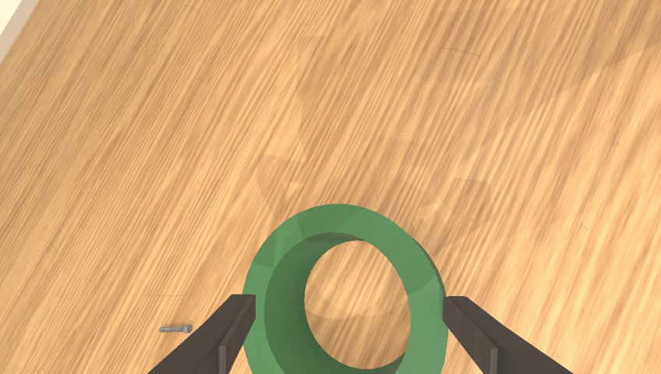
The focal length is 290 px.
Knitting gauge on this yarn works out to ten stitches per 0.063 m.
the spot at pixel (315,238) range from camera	0.161 m
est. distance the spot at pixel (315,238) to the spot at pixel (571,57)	0.187 m
